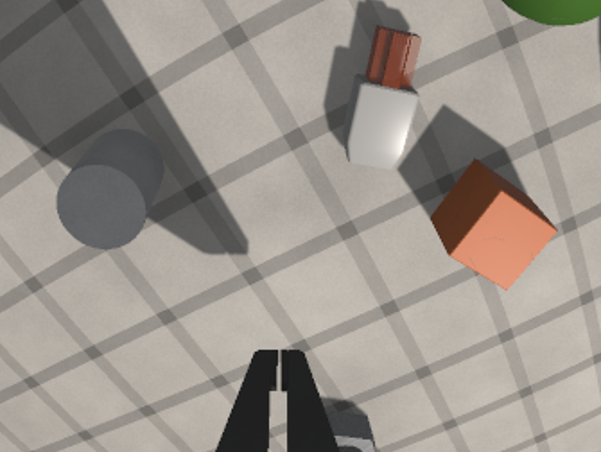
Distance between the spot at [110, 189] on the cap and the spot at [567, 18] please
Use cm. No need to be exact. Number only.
12
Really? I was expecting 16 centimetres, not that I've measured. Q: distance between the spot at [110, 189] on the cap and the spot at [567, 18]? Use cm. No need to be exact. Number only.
12
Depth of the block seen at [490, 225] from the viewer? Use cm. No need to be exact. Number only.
16
